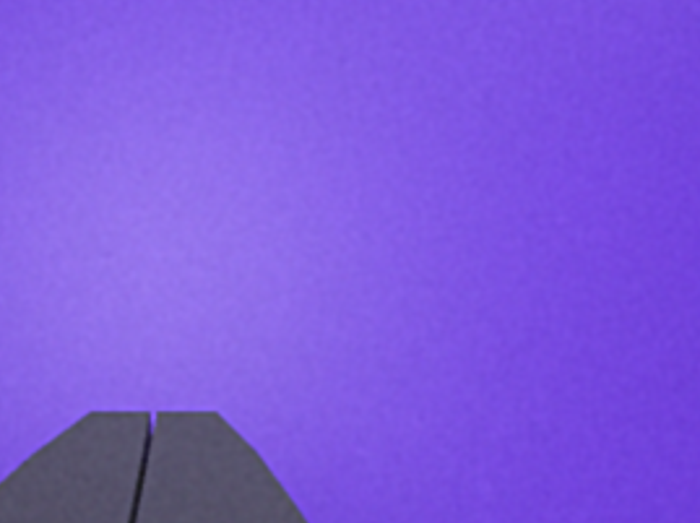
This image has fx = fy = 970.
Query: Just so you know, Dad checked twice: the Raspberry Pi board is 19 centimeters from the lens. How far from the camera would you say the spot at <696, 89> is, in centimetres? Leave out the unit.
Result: 18.9
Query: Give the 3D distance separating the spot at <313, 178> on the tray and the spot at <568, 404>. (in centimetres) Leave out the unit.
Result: 5.9
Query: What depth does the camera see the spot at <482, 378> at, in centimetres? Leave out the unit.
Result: 16.9
